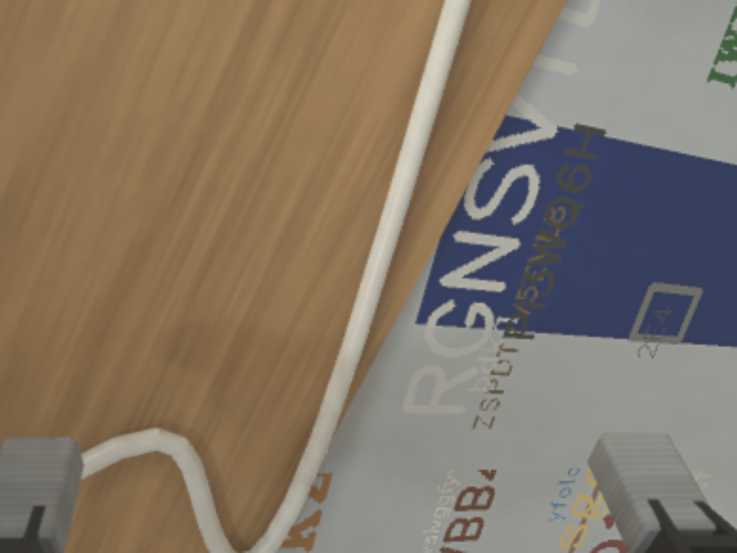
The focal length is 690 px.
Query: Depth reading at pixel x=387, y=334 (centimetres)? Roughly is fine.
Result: 15 centimetres
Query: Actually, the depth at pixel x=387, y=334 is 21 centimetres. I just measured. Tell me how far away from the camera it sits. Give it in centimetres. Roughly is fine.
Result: 21 centimetres
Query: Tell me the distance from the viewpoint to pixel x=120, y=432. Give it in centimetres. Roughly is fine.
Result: 18 centimetres
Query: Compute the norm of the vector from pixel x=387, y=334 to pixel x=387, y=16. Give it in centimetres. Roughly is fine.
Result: 9 centimetres
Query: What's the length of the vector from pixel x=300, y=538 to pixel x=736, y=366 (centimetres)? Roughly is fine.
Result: 19 centimetres
